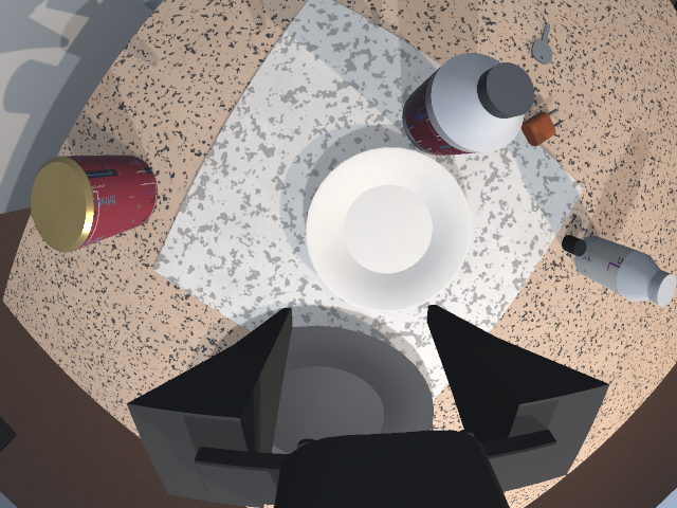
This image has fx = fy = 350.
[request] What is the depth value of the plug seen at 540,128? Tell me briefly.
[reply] Roughly 10.8 inches.
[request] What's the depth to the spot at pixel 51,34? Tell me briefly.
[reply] Around 11.6 inches.
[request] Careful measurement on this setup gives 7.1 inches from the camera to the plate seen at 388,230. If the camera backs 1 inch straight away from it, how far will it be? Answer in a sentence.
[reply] That comes to 8.1 inches.
